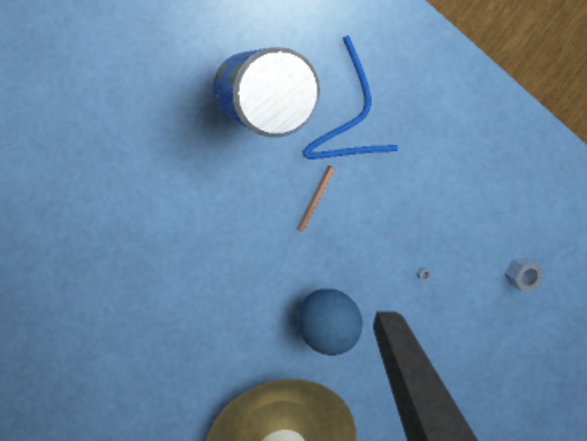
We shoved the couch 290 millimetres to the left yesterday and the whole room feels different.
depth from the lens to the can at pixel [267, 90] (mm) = 329
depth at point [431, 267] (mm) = 571
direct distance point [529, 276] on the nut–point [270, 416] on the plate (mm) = 343
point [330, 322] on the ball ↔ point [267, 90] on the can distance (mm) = 250
